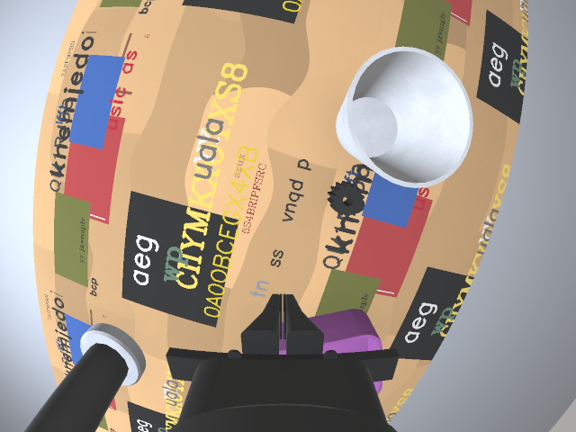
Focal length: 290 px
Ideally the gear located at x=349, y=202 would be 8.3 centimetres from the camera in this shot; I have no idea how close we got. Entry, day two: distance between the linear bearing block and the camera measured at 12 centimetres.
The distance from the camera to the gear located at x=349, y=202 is 24.8 centimetres.
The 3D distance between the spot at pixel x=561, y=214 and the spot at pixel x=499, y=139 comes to 183.3 centimetres.
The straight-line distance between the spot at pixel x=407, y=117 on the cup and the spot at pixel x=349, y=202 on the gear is 9.1 centimetres.
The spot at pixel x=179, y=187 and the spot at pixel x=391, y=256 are 21.7 centimetres apart.
